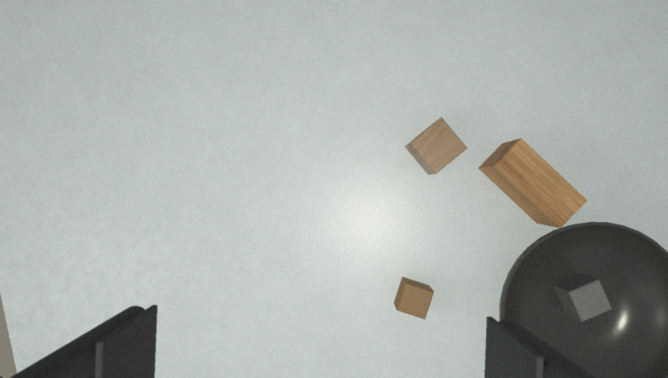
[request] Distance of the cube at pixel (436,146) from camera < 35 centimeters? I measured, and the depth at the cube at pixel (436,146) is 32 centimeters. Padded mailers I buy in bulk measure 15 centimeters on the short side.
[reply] Yes.
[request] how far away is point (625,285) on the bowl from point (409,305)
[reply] 19 centimeters.
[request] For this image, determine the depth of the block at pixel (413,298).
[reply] 33 centimeters.
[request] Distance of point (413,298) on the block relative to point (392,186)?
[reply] 10 centimeters.
